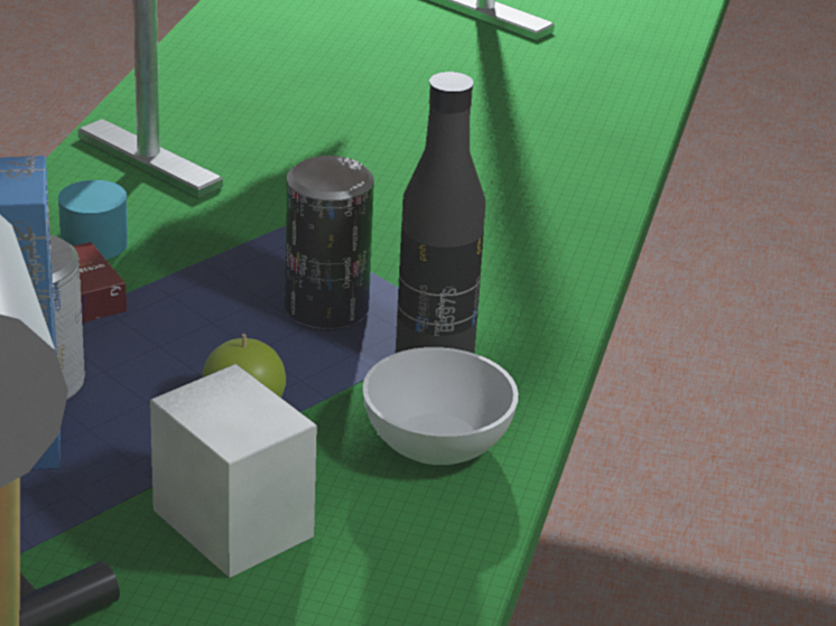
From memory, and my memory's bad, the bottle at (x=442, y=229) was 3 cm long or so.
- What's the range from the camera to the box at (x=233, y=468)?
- 117 cm
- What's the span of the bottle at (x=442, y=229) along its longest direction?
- 21 cm
